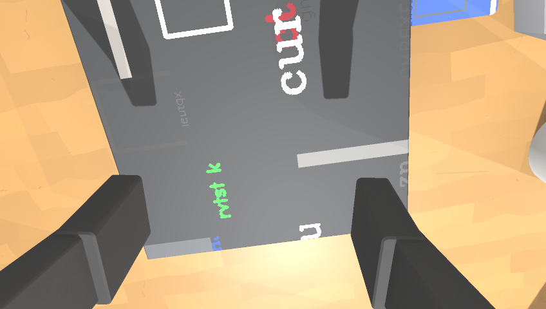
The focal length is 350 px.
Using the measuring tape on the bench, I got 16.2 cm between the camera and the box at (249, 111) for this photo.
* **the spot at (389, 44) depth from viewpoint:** 15.2 cm.
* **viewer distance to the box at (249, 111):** 16.2 cm.
